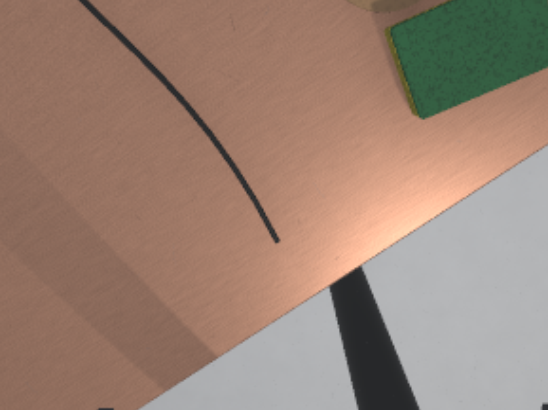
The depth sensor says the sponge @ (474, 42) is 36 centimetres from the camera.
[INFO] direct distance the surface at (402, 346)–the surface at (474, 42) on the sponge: 107 centimetres
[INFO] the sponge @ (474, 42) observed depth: 36 centimetres
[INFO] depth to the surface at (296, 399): 135 centimetres
